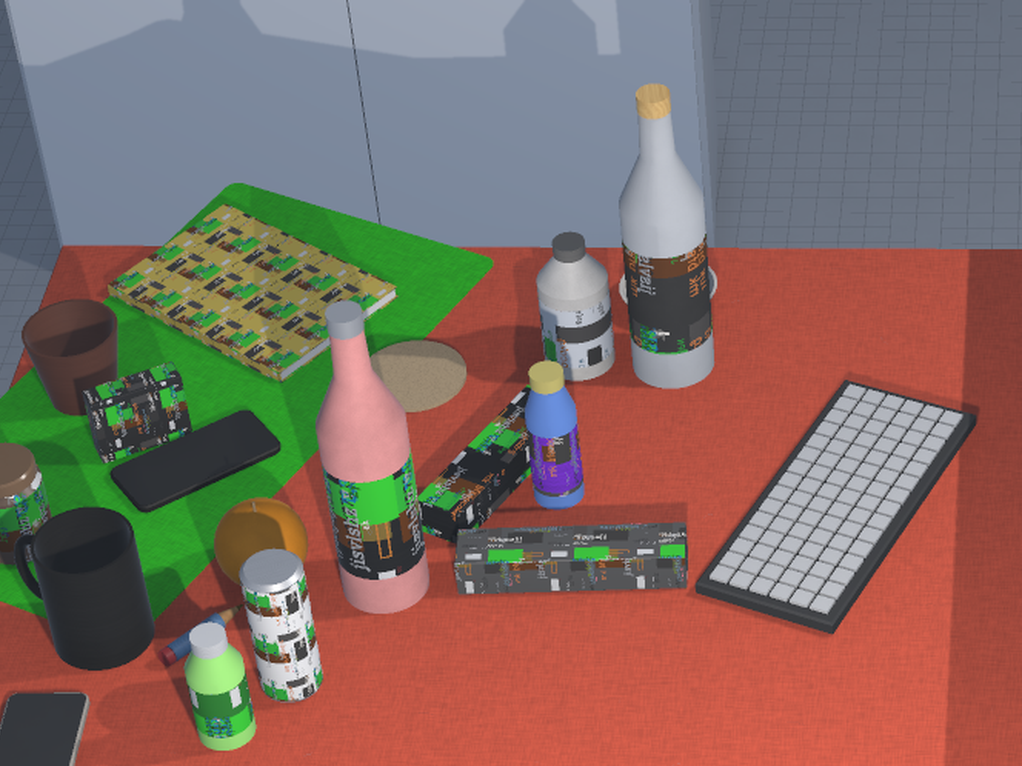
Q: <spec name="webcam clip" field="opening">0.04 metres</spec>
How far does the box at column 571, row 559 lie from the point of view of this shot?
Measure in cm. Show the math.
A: True size ≈ 20.0 cm
Edges: (454, 561), (686, 555)
Apparent size = √((686 - 454)² + (561 - 555)²) = 232 px
Focal length ≈ 3400 px
Distance = focal length × true size / apparent size = 3400 × 20.0 / 232 = 293.1 cm
